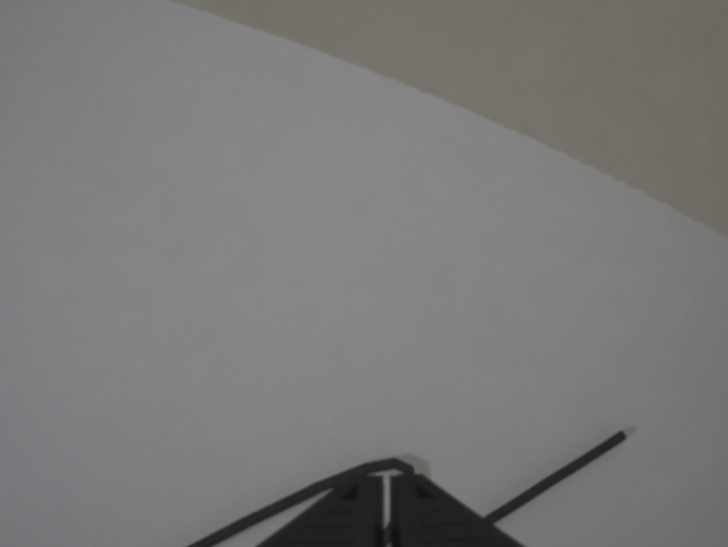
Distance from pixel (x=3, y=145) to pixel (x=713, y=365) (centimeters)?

36.2

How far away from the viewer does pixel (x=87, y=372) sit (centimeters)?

21.6

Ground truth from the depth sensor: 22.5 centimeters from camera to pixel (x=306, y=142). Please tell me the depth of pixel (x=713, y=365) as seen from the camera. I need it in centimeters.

21.7

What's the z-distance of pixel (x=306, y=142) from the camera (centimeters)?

22.5

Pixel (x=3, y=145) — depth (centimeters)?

21.6

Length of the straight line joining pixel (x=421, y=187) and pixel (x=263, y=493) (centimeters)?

13.4

